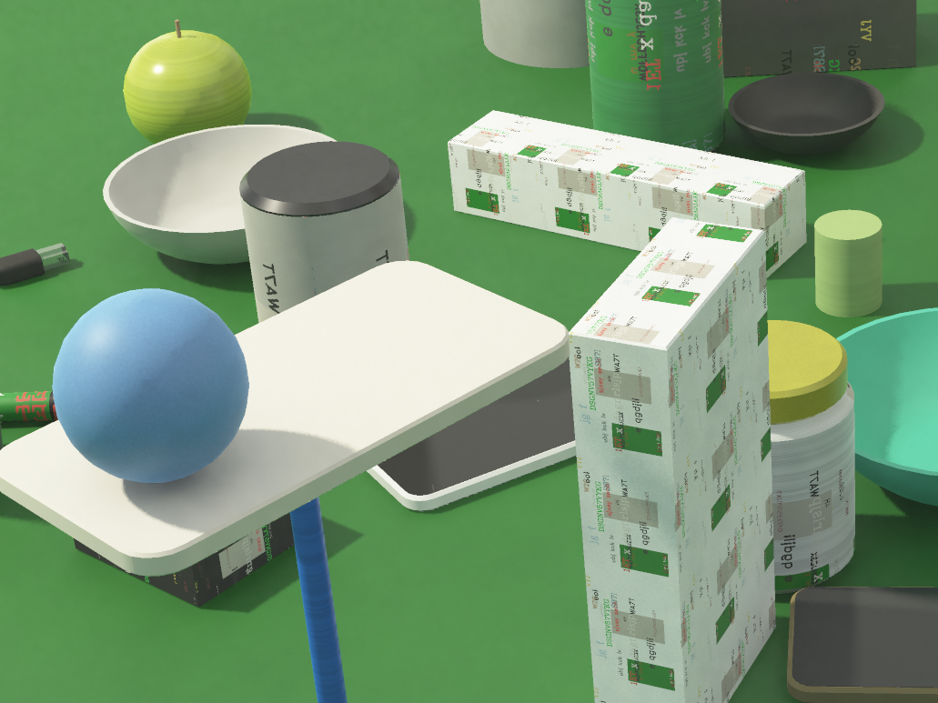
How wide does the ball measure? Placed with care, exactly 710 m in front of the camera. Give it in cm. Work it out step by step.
710 m can't be right, so I'll go by the picture.
Distance ~ 71.1 cm
Endpoints: (53, 385), (248, 385)
Size in the image = 248 - 53 = 195 px
Focal length ~ 2470 px
Physical size = distance * size in the image / focal length = 71.1 * 195 / 2470 = 5.6 cm
